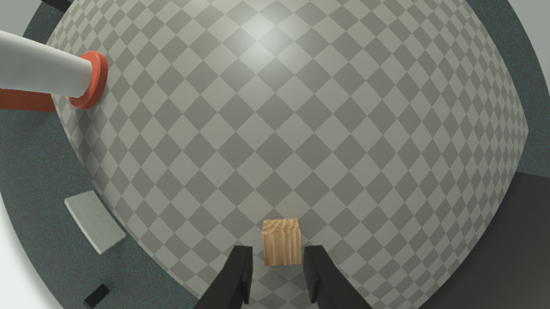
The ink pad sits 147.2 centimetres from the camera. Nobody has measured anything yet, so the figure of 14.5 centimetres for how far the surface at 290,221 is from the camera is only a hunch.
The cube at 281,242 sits 18.5 centimetres from the camera.
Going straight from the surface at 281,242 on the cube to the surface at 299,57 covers 19.5 centimetres.
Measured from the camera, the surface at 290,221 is 21.3 centimetres away.
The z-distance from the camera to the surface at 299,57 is 20.8 centimetres.
